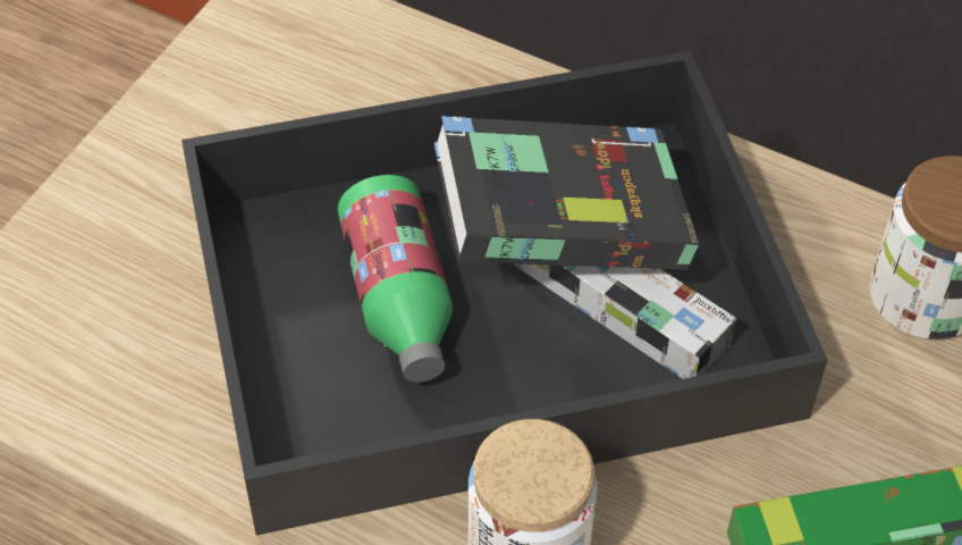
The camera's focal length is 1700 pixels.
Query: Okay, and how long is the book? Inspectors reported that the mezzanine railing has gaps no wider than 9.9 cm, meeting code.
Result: My estimate is 17.4 cm.
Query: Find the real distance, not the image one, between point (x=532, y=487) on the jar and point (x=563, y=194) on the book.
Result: Straight line: 24.4 cm.
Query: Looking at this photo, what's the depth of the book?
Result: I'd say 120.7 cm.
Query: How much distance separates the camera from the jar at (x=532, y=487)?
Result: 105.4 cm or so.
